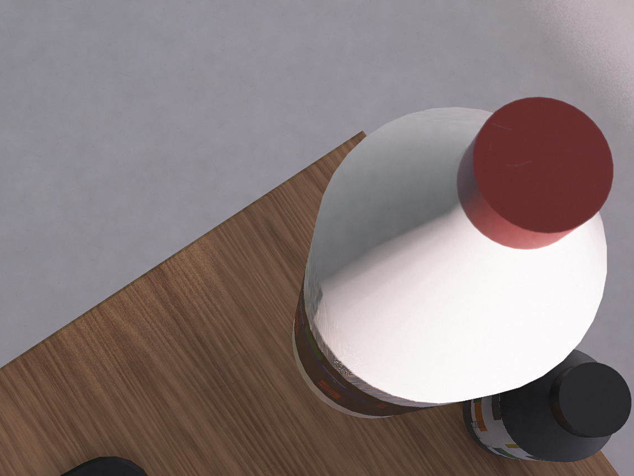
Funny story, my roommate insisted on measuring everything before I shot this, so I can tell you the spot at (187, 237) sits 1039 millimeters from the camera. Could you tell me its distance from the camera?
1039 millimeters
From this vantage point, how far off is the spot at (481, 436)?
~354 millimeters
